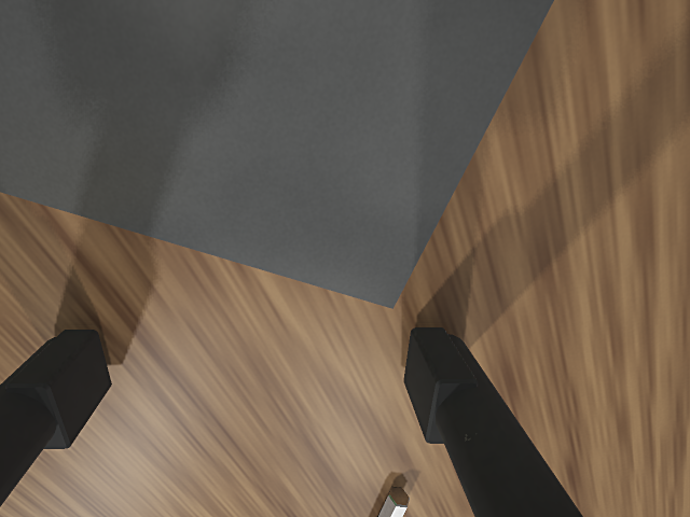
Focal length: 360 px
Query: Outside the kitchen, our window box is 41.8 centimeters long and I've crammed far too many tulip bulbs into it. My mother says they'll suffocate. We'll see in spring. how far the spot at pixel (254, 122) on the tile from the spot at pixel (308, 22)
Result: 1.7 centimeters
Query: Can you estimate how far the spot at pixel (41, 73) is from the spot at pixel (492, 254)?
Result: 8.7 centimeters
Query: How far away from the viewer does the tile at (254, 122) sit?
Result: 5.9 centimeters
